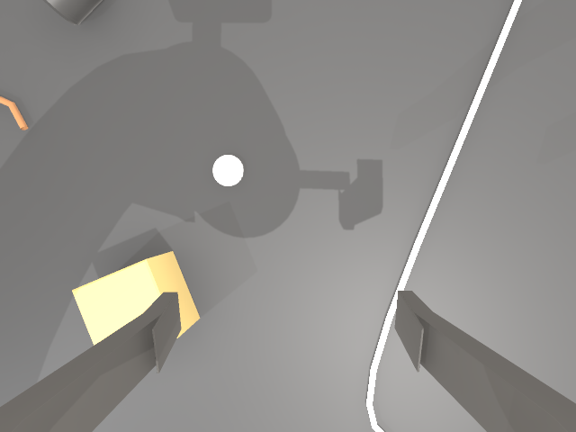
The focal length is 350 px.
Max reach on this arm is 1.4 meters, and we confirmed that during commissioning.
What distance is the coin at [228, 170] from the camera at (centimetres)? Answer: 24.2 cm.
